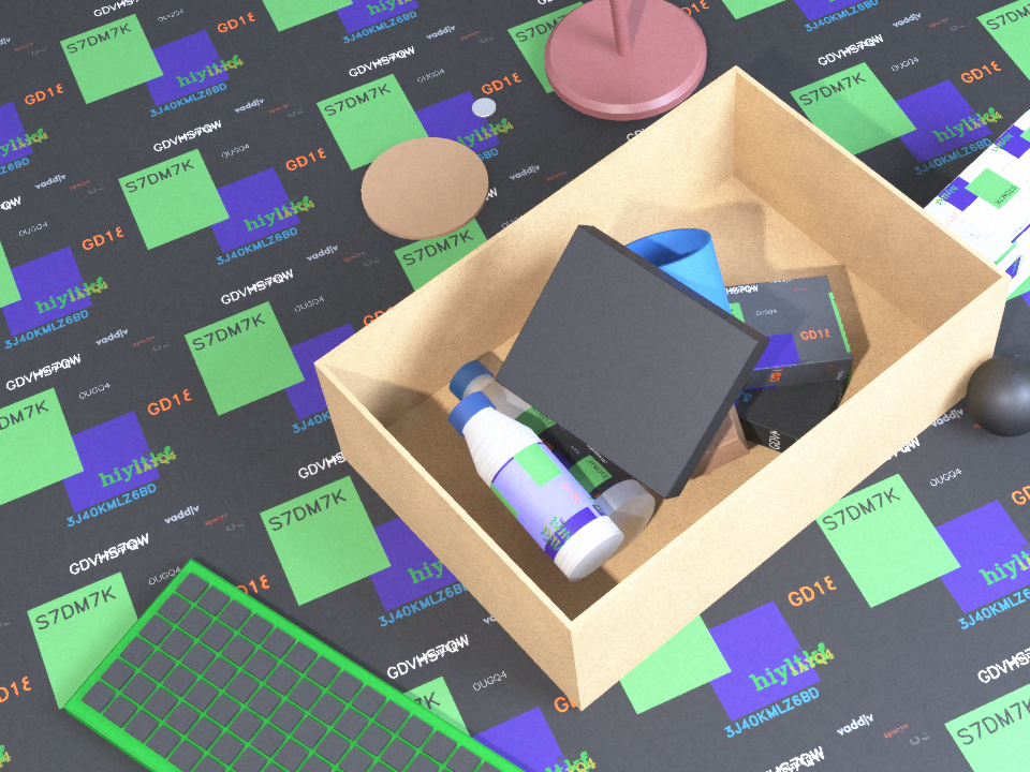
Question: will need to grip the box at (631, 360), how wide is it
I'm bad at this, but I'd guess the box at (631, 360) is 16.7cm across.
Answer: 14.4cm

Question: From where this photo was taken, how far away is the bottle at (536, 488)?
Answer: 115.3cm

